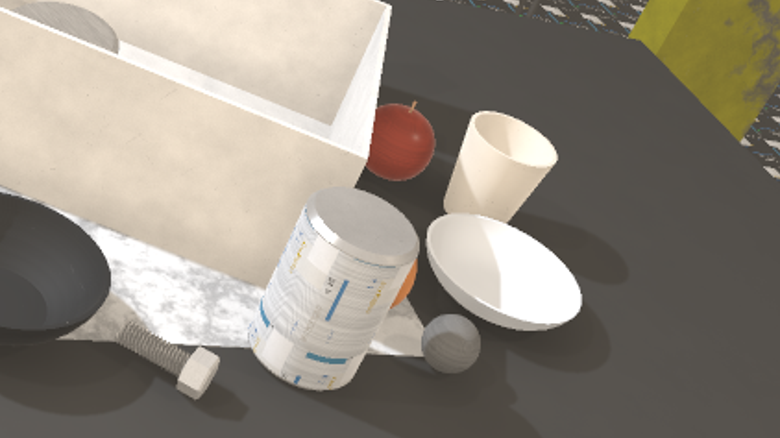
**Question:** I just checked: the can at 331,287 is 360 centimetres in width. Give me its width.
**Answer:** That 360 centimetres doesn't fit this picture. I'd estimate 7.1 centimetres.

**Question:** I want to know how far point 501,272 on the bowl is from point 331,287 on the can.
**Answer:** approximately 27.9 centimetres

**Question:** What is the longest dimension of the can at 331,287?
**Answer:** approximately 12.6 centimetres

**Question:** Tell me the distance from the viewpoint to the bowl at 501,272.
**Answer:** approximately 102.6 centimetres

